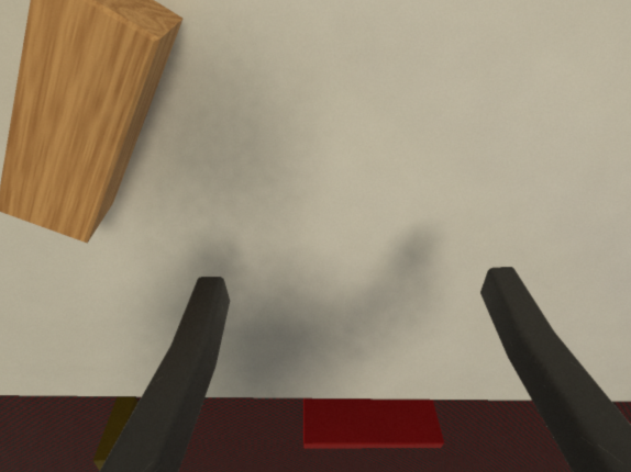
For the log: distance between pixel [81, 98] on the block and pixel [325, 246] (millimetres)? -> About 120mm
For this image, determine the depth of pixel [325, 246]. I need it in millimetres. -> About 201mm
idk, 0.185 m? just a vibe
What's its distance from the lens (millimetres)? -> About 201mm
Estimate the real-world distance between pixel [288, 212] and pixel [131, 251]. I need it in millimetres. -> About 83mm
